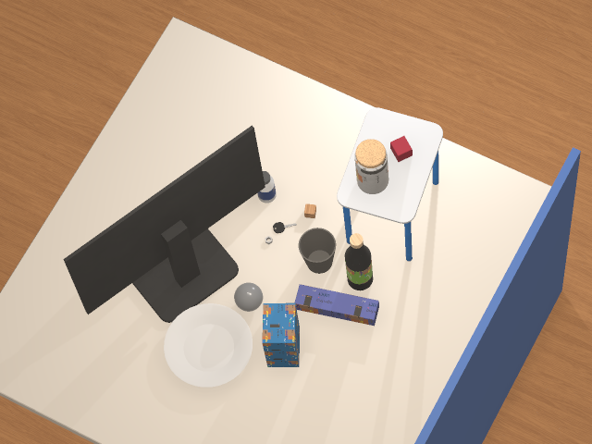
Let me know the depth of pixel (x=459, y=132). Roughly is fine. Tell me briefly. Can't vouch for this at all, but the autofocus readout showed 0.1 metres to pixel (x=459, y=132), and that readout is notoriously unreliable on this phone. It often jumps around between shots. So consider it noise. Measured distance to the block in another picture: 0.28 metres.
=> Maybe 5.7 metres.
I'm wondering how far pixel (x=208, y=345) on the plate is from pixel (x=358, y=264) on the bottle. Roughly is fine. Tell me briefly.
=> approx 0.4 metres
